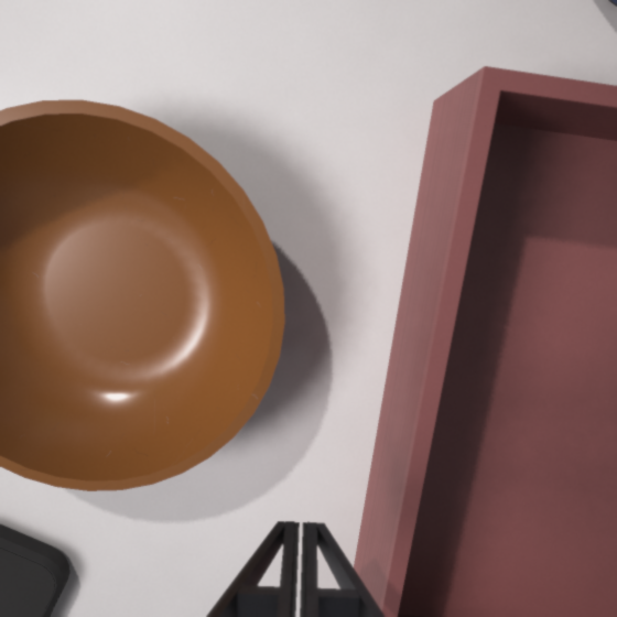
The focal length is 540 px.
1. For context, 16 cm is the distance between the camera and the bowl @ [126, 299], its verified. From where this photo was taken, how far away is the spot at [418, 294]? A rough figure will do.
Depth: 14 cm.
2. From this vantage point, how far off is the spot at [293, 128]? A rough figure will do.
The depth is 15 cm.
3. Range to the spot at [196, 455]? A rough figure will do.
That's 15 cm.
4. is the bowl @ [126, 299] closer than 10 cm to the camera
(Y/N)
N.
